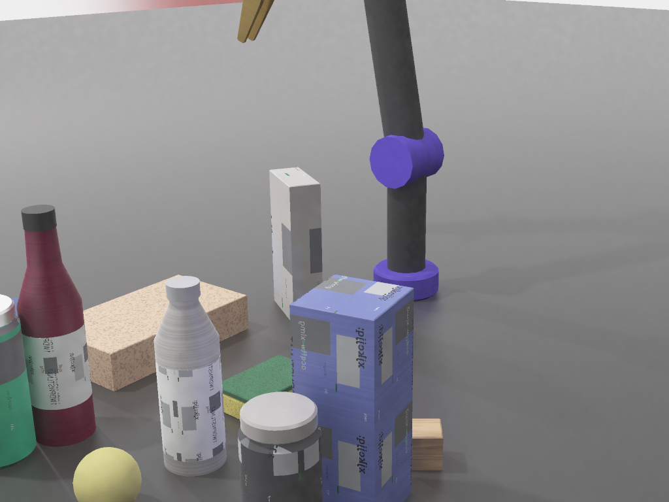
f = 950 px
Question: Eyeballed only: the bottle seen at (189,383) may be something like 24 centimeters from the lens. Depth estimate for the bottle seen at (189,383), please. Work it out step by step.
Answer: Physical span ≈ 5.7 cm
Edges: (157, 378), (221, 373)
Apparent span = √((221 − 157)² + (378 − 373)²) = 64 px
Depth = focal length × physical span / apparent span = 950 × 5.7 / 64 = 84.6 cm
